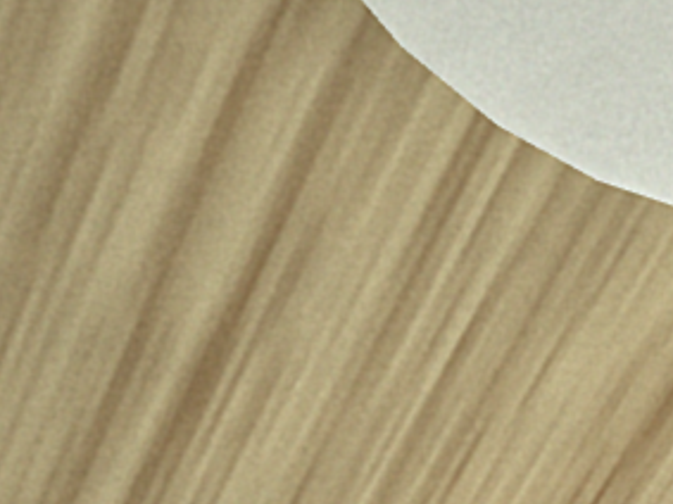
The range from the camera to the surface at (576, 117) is 0.181 m.
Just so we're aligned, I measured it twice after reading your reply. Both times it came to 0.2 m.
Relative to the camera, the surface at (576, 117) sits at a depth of 0.2 m.
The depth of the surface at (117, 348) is 0.234 m.
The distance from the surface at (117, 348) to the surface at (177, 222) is 0.03 m.
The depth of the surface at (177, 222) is 0.222 m.
